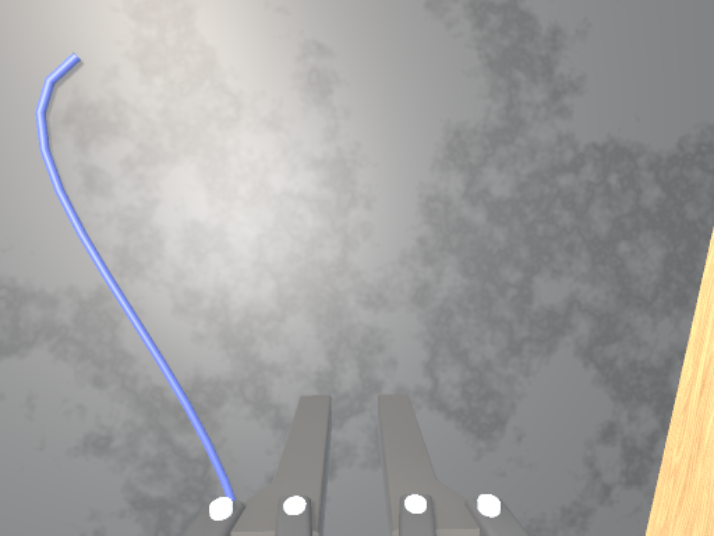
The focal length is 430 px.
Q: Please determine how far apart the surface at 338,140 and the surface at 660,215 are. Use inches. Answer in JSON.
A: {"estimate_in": 7.7}
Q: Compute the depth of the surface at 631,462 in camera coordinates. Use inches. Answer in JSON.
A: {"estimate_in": 10.1}
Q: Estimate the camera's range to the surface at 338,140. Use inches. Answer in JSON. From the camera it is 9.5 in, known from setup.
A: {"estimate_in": 9.5}
